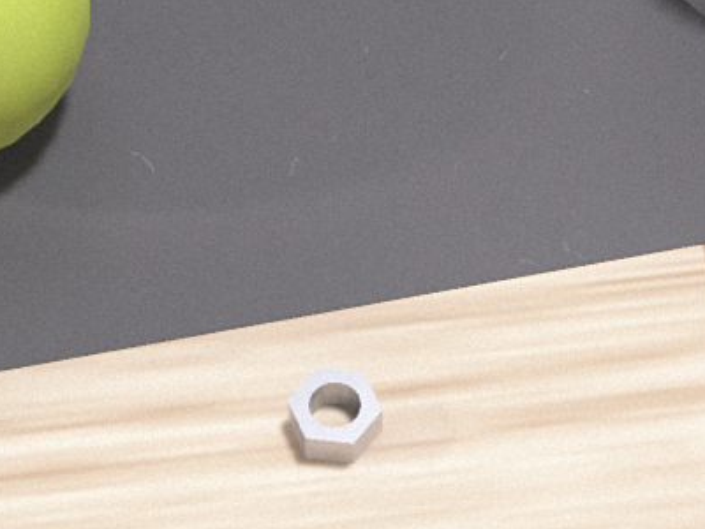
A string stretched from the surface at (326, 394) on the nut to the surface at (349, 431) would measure 0.015 metres.
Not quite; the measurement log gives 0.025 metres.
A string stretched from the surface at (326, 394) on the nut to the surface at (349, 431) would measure 0.025 metres.
